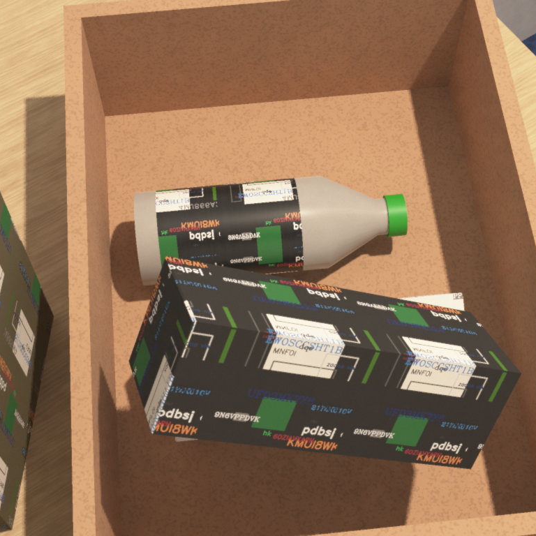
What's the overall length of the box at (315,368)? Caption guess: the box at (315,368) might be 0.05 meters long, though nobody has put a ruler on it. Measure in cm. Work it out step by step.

Depth ≈ 59.8 cm
Edge pixels: (136, 340), (502, 408)
Span in the image = √((502 - 136)² + (408 - 340)²) = 372 px
Focal length ≈ 1090 px
Real span = depth · span in the image / focal length = 59.8 · 372 / 1090 = 20.4 cm
